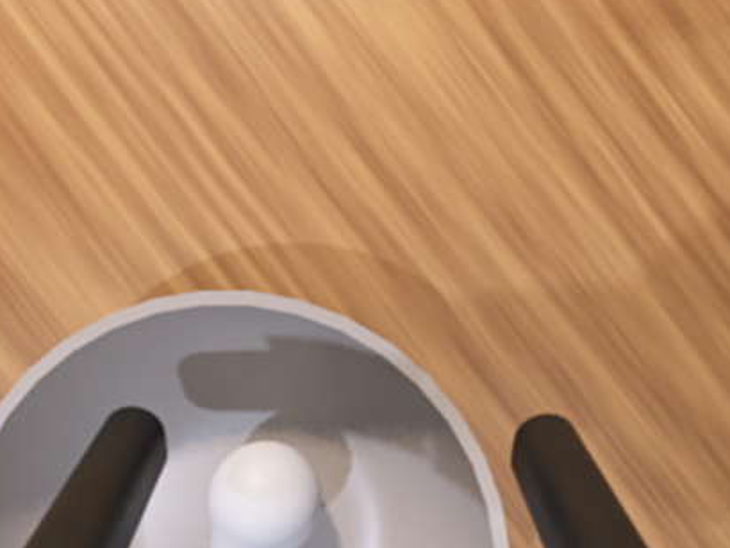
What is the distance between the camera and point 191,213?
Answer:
Approx. 16.1cm.
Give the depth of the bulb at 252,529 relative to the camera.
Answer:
Approx. 13cm.
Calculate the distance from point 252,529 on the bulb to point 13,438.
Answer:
Approx. 5.7cm.
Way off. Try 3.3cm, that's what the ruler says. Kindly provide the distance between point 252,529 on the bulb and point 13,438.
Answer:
3.3cm.
